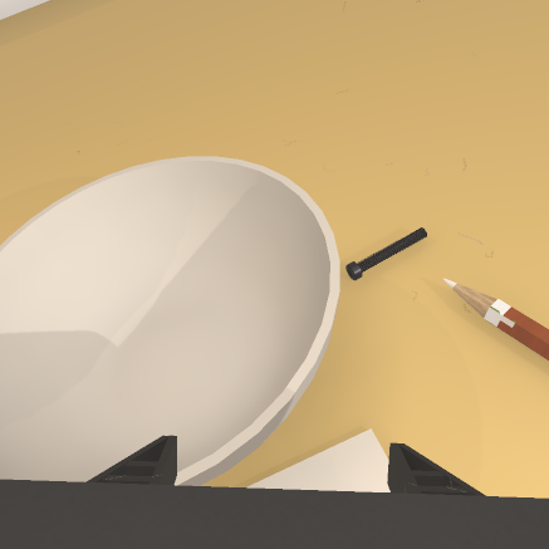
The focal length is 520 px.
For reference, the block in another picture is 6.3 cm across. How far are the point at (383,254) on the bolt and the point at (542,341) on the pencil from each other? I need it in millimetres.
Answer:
69
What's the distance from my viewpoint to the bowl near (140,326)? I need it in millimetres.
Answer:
224
